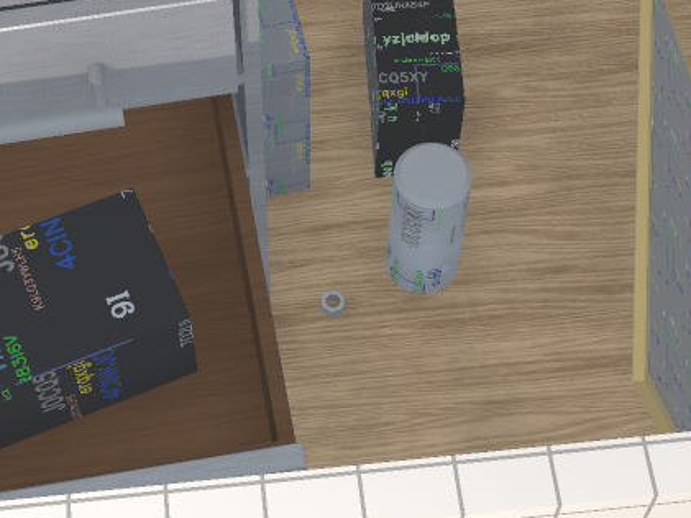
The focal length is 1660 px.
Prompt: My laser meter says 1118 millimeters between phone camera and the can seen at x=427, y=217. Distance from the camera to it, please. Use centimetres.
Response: 111.8 cm

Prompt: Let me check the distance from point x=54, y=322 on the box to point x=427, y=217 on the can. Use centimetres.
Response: About 37.1 cm

